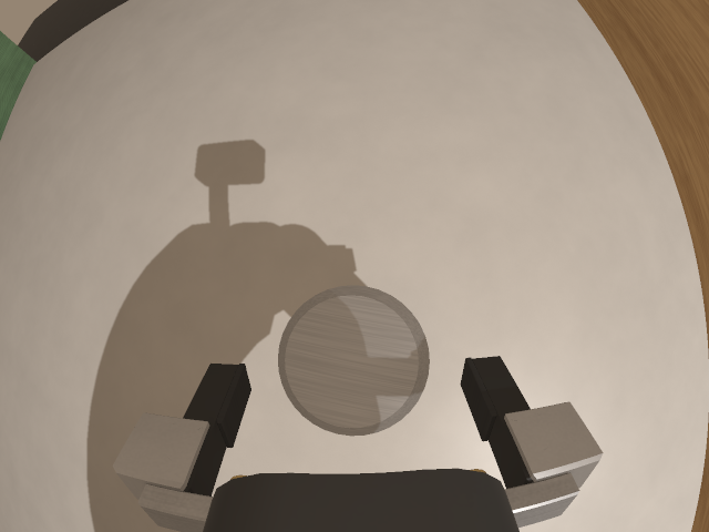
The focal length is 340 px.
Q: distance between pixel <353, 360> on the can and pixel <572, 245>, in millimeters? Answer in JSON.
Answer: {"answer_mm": 220}
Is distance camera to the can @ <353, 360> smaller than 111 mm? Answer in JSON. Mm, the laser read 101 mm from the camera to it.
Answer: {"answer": true}
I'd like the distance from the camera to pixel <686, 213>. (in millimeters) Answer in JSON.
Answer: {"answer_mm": 329}
